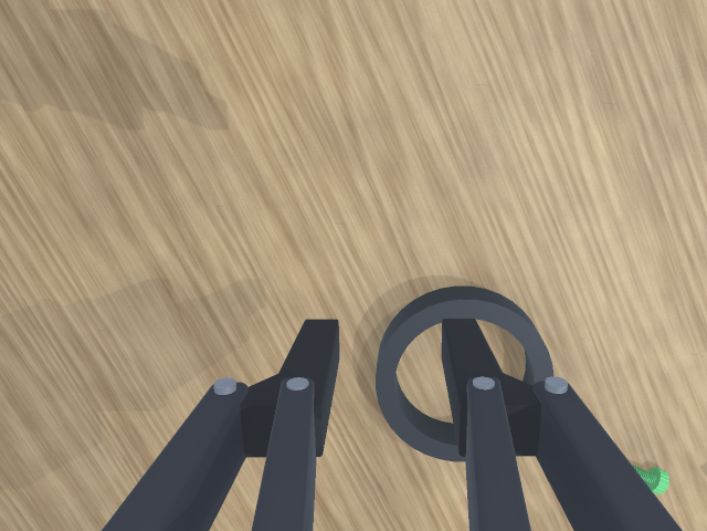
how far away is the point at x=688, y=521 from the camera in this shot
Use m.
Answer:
Measured from the camera, the point at x=688, y=521 is 0.364 metres away.
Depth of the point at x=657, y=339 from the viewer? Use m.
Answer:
Along the camera's viewing axis, the point at x=657, y=339 is 0.335 metres out.
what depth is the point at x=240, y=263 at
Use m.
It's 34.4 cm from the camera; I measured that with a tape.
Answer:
The point at x=240, y=263 has a depth from the camera of 0.344 metres.
